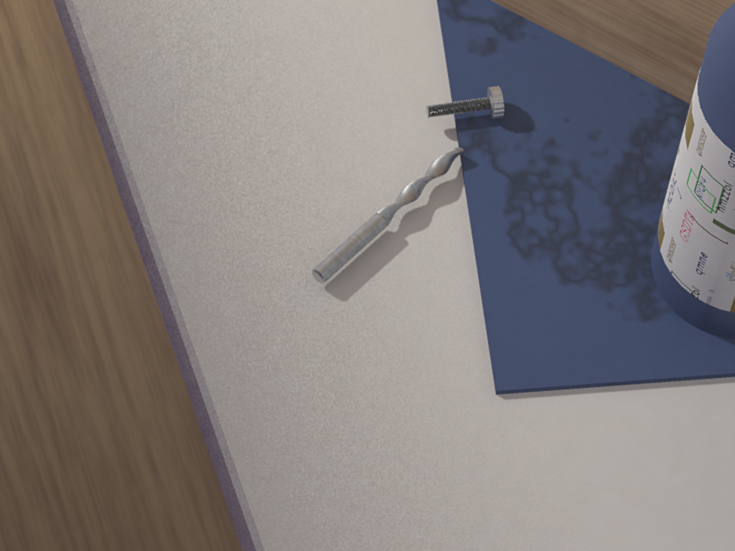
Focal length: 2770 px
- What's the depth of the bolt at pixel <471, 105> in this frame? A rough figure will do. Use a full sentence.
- The distance between the lens and the bolt at pixel <471, 105> is 83 centimetres.
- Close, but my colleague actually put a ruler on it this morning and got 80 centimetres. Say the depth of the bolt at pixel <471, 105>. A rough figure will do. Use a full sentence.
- The bolt at pixel <471, 105> sits 80 centimetres from the camera.
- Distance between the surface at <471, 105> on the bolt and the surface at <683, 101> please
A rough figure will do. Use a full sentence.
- A string stretched from the surface at <471, 105> on the bolt to the surface at <683, 101> would measure 6 centimetres.
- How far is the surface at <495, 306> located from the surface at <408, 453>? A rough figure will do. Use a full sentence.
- The 3D distance between the surface at <495, 306> and the surface at <408, 453> comes to 5 centimetres.
